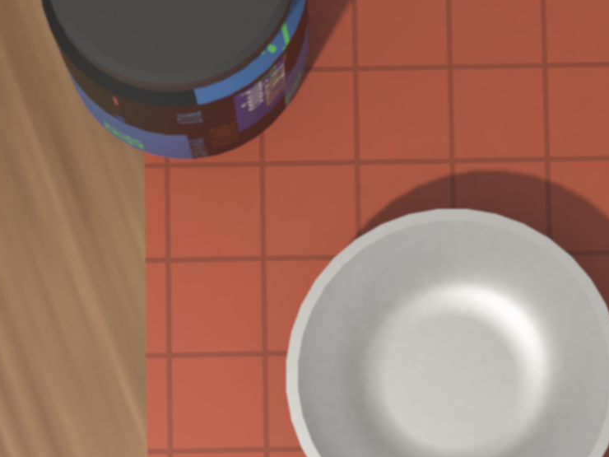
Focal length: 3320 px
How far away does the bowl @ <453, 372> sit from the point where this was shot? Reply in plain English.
It's about 34.8 inches away.
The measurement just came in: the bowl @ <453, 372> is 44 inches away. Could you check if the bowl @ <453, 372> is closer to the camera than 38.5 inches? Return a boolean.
false
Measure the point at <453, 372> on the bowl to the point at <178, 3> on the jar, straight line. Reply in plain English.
7.6 inches
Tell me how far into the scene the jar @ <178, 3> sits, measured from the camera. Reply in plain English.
Depth: 39 inches.
